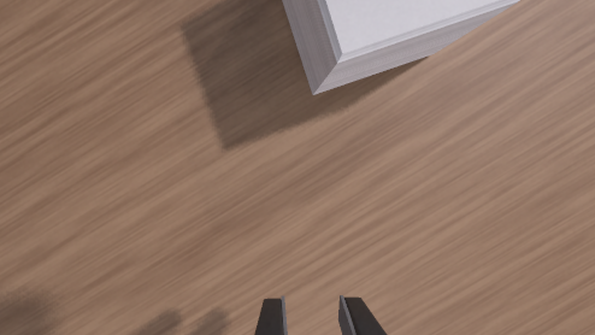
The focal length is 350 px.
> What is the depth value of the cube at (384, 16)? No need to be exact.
Roughly 8 centimetres
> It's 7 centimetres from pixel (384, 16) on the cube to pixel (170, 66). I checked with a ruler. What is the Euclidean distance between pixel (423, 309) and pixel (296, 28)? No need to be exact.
Roughly 10 centimetres
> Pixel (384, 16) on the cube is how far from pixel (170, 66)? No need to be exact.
7 centimetres
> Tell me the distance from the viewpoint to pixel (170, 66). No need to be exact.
Roughly 11 centimetres
